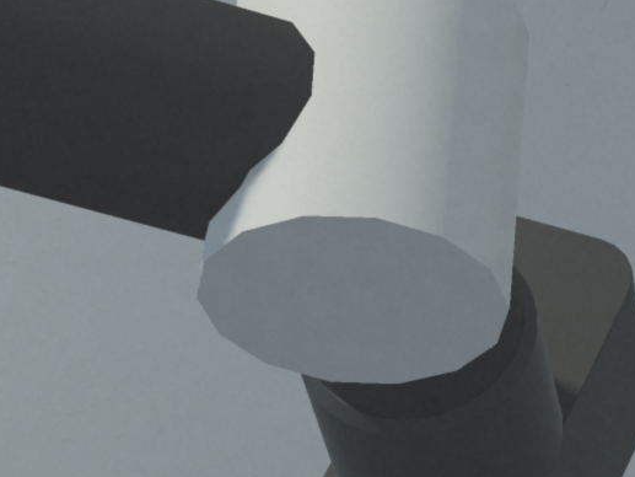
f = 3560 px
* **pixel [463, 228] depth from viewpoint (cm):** 81
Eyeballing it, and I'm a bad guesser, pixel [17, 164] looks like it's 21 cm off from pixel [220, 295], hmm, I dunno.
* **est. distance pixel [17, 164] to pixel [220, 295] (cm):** 6
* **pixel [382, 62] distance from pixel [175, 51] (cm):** 5
